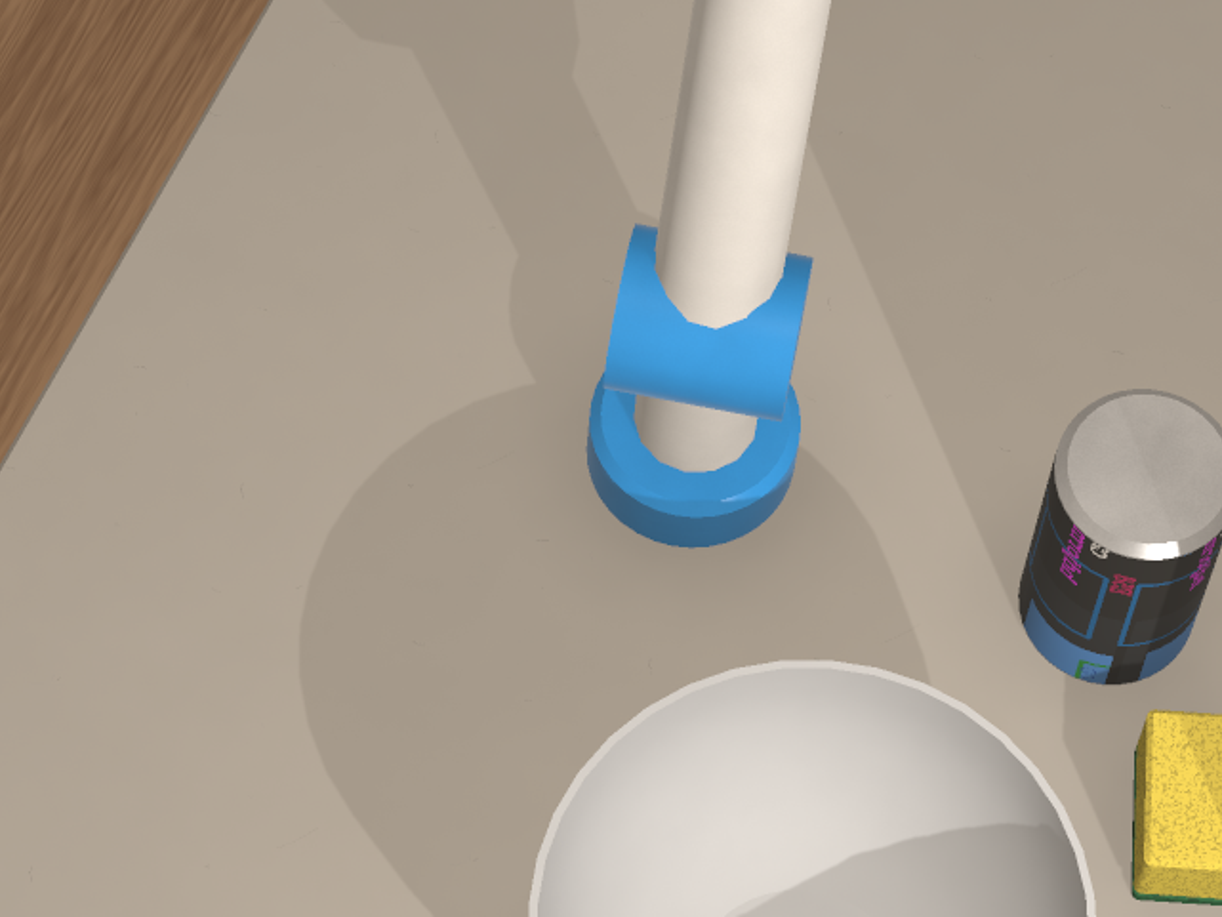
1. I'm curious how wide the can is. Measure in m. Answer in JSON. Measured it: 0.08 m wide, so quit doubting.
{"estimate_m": 0.08}
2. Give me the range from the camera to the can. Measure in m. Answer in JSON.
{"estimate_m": 2.29}
